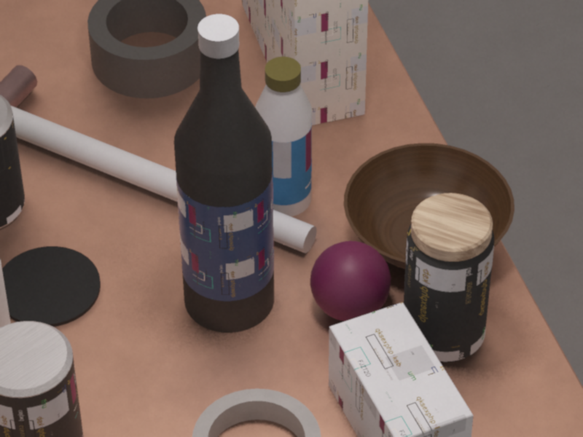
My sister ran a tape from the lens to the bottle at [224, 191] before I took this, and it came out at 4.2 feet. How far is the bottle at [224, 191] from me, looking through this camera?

4.2 feet.

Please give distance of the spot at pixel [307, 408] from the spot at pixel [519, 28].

4.2 feet.

